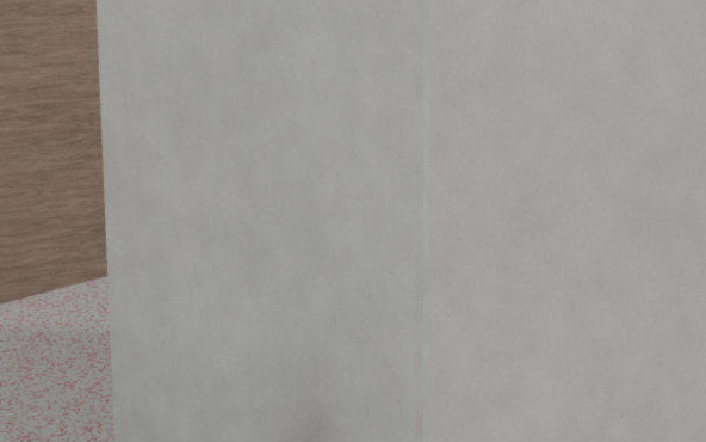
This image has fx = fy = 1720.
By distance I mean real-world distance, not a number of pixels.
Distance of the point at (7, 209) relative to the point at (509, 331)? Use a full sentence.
The segment joining the point at (509, 331) and the point at (7, 209) has a length of 286.8 cm.

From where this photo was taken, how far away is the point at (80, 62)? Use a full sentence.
Measured from the camera, the point at (80, 62) is 342.2 cm away.

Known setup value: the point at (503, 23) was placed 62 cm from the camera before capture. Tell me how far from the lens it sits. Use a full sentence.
The point at (503, 23) has a depth from the camera of 62 cm.

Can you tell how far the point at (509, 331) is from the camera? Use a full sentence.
In camera coordinates, the point at (509, 331) has a depth of 65.4 cm.

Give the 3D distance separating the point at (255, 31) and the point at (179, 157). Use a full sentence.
The direct distance between the point at (255, 31) and the point at (179, 157) works out to 10.6 cm.

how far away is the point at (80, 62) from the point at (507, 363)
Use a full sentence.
A straight line from the point at (507, 363) to the point at (80, 62) would be 283 cm long.

